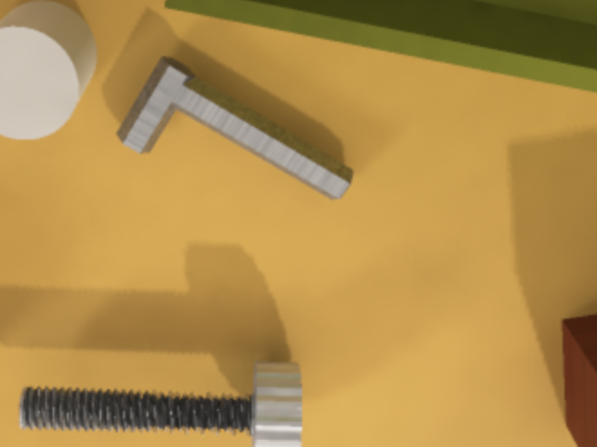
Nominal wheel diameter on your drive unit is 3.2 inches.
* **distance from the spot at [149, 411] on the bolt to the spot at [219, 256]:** 1.8 inches
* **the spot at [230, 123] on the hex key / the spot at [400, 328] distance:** 3.1 inches
